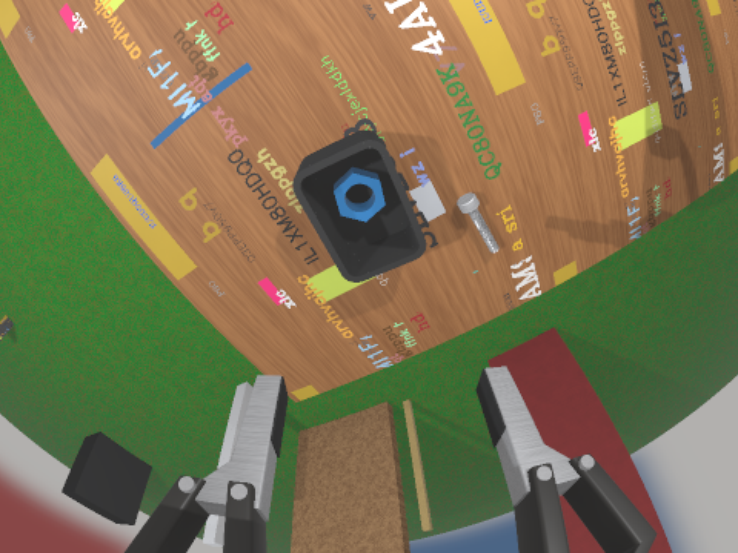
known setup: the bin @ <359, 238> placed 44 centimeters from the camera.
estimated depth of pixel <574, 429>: 157.6 centimeters.
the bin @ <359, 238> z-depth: 44 centimeters.
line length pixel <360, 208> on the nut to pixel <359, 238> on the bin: 5 centimeters.
